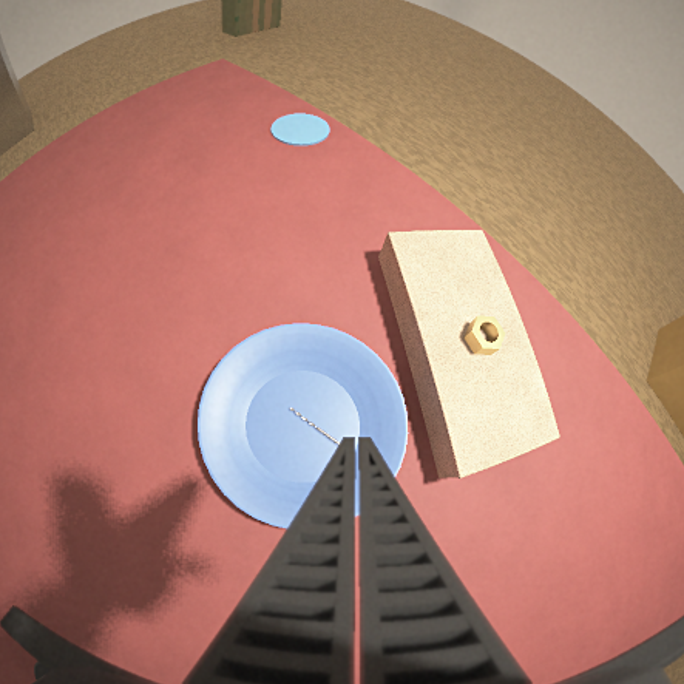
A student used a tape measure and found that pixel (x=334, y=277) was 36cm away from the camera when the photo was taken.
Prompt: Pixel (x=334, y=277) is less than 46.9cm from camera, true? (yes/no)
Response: Yes.

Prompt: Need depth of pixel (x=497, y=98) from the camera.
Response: 181.4cm.

